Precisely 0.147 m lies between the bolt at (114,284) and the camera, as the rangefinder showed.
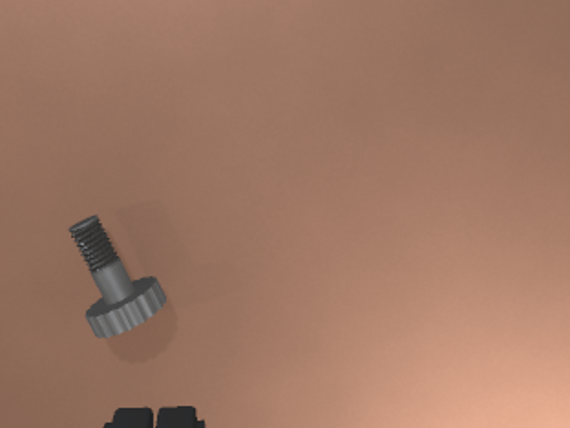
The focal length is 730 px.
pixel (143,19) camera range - 0.147 m
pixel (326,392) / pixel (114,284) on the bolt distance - 0.055 m
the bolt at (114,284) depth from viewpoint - 0.147 m
